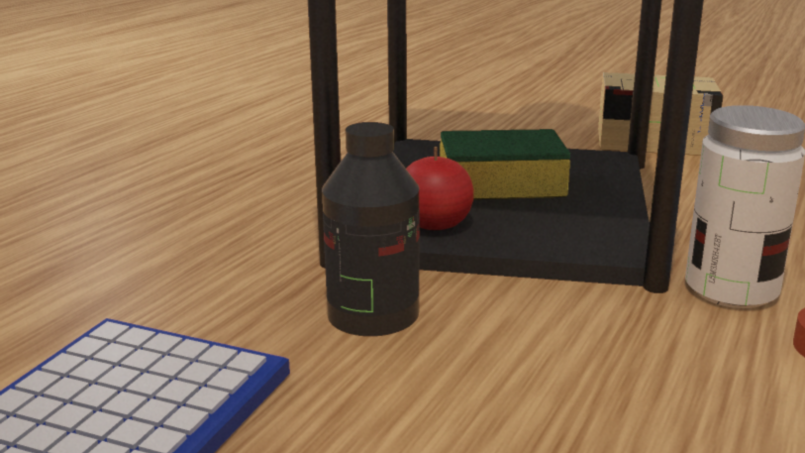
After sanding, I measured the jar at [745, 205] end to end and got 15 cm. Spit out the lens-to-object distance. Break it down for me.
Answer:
Physical size = 15.0 cm (as stated)
Edge pixels: (727, 305), (760, 106)
Size in pixels = sqrt((760 - 727)^2 + (305 - 106)^2) = 202 px
Focal length ≈ 880 px
Distance from the camera = focal length * physical size / size in pixels = 880 * 15.0 / 202 = 65.3 cm
